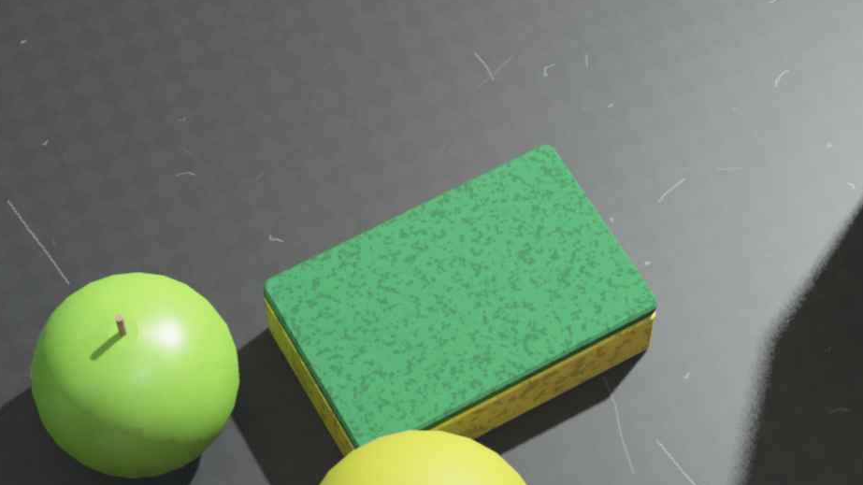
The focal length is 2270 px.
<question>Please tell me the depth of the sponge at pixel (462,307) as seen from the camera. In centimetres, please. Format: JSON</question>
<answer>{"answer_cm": 73.3}</answer>
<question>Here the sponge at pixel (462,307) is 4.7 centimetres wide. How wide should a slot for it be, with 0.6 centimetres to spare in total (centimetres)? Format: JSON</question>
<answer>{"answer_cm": 5.3}</answer>
